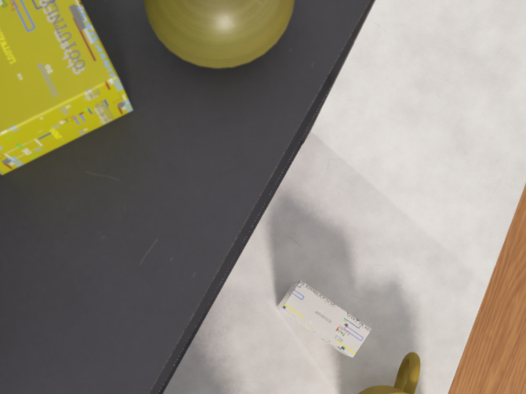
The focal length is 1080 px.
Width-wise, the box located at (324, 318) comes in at 3.2 cm.
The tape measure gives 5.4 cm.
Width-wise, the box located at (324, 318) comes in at 5.4 cm.
